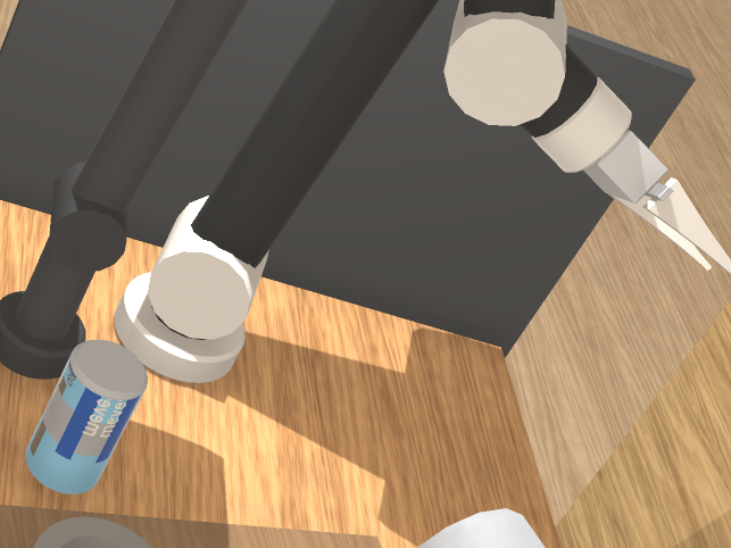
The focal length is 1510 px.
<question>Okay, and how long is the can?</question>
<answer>13.3 centimetres.</answer>
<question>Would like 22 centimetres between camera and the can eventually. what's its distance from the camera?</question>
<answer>119.9 centimetres.</answer>
